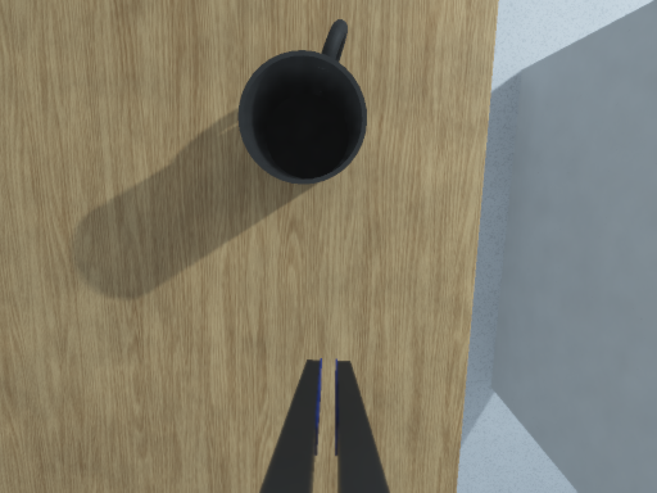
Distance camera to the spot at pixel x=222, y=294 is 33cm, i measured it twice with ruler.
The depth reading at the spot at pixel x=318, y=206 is 32cm.
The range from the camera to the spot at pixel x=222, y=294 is 33cm.
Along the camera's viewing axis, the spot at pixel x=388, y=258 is 32.9cm out.
